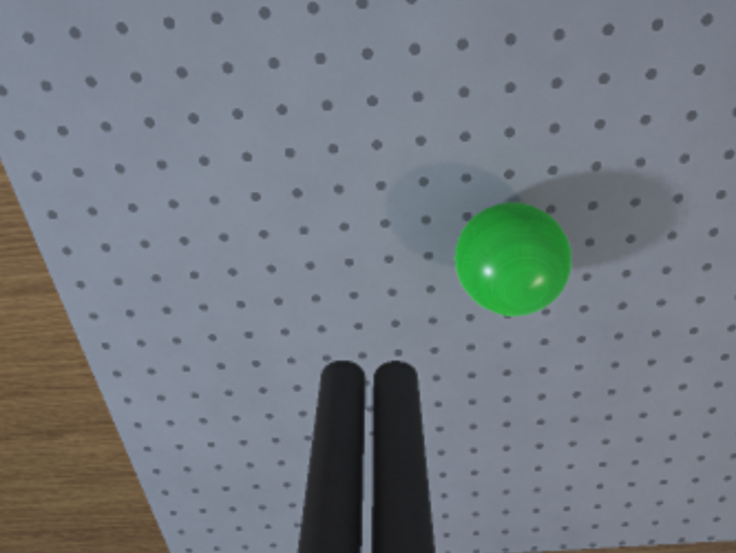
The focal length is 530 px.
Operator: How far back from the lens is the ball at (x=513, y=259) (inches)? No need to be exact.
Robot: 11
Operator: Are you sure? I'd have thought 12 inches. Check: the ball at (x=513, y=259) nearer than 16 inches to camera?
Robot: yes
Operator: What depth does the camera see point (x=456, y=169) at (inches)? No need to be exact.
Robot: 12
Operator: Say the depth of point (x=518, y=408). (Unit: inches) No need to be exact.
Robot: 16
